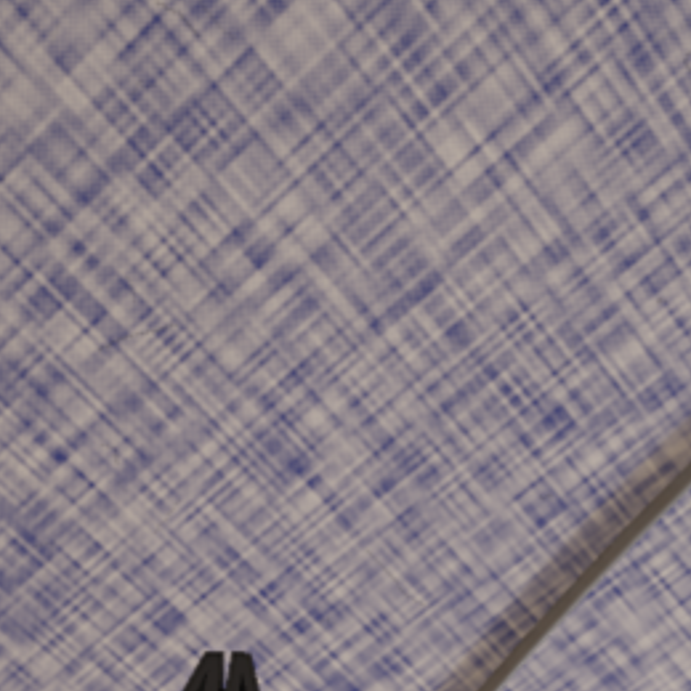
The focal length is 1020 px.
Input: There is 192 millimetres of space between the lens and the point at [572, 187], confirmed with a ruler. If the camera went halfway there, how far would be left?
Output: Going by the figure you gave, it's 96 millimetres.
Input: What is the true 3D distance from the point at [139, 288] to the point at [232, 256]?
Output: Straight line: 18 millimetres.
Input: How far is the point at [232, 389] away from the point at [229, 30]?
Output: Straight line: 62 millimetres.
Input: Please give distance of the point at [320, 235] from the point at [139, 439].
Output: It comes to 52 millimetres.
